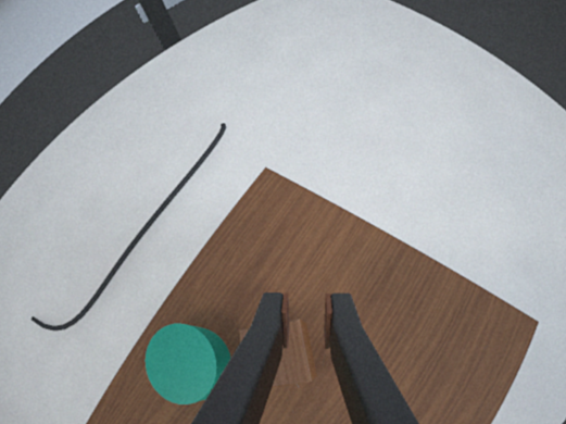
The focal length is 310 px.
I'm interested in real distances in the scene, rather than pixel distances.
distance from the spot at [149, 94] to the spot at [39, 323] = 317 mm
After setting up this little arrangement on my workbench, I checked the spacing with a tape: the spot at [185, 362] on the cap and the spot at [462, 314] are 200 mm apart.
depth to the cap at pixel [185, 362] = 184 mm
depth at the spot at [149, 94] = 367 mm
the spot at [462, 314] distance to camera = 190 mm
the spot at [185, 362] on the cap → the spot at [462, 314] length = 200 mm
